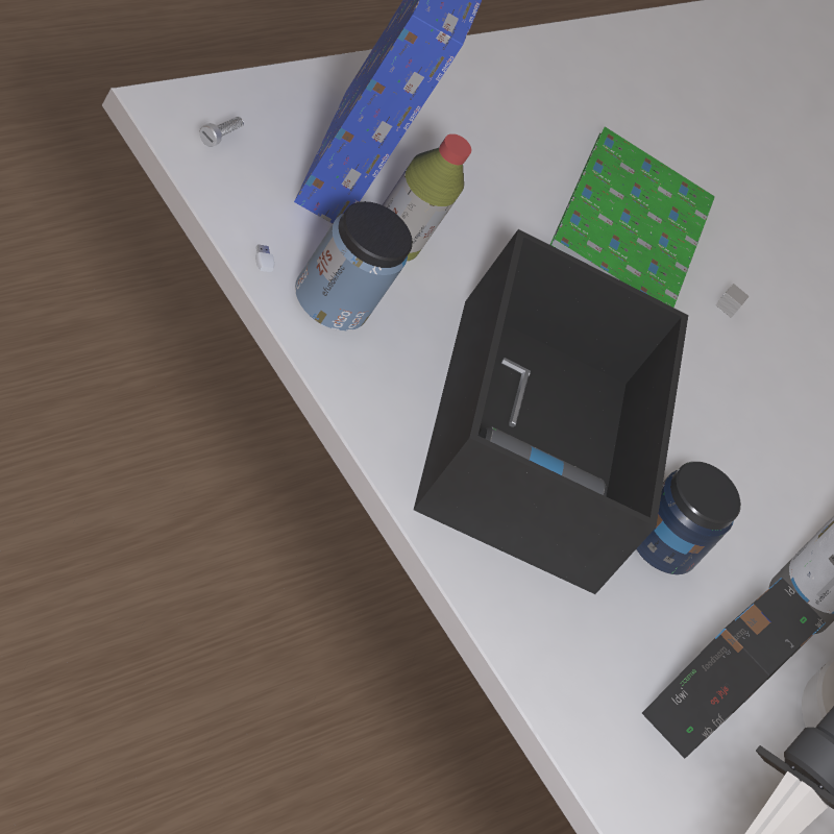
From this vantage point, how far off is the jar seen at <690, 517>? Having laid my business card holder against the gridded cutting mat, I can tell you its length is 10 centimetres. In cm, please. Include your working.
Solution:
Real span ≈ 11.6 cm
Edge pixels: (660, 569), (718, 468)
Apparent span = √((718 − 660)² + (569 − 468)²) = 116 px
Focal length ≈ 2510 px
Distance from the camera = focal length × real span / apparent span = 2510 × 11.6 / 116 = 251.0 cm
